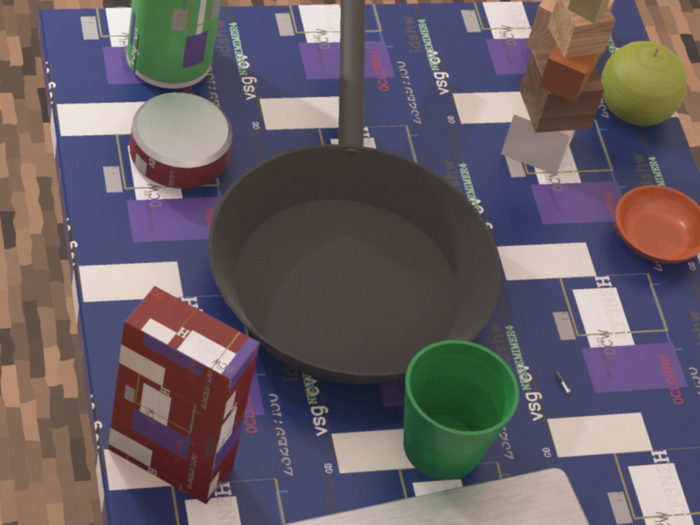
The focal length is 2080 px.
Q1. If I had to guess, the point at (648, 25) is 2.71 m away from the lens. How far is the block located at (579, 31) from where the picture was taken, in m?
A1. 1.71 m.

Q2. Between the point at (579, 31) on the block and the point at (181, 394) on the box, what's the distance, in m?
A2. 0.48 m.

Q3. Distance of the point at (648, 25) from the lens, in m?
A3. 3.17 m.

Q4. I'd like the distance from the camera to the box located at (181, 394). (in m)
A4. 1.49 m.

